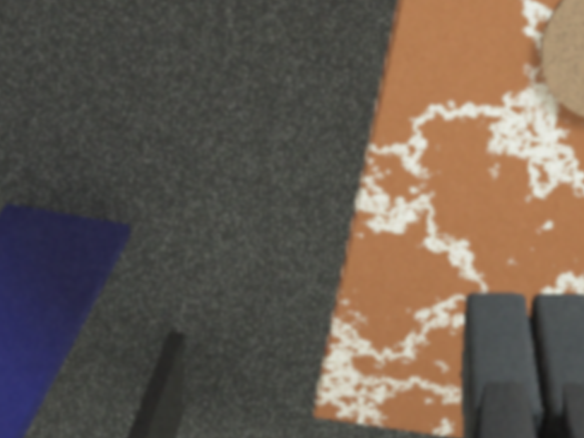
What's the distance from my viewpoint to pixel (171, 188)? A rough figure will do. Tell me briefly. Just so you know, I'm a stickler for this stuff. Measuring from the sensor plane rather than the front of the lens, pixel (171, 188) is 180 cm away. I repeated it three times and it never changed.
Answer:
The camera sees pixel (171, 188) at a depth of 180 cm.
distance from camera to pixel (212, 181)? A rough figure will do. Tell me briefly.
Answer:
Pixel (212, 181) has a depth from the camera of 177 cm.
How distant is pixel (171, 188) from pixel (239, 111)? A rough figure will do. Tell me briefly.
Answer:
Measured in 3D, the distance from pixel (239, 111) to pixel (171, 188) is 30 cm.
